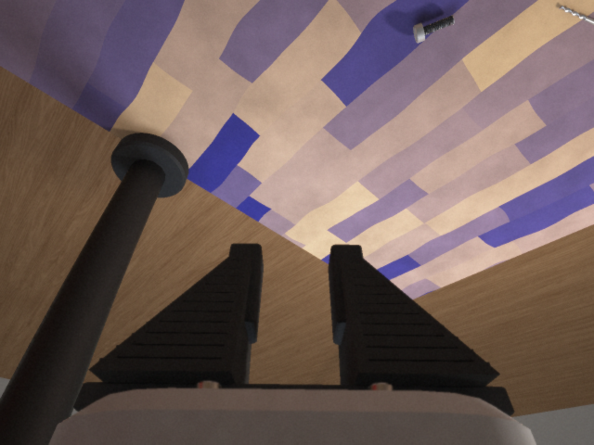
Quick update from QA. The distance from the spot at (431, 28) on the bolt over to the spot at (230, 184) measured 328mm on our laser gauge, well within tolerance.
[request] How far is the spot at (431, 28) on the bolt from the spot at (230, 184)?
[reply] 328mm.
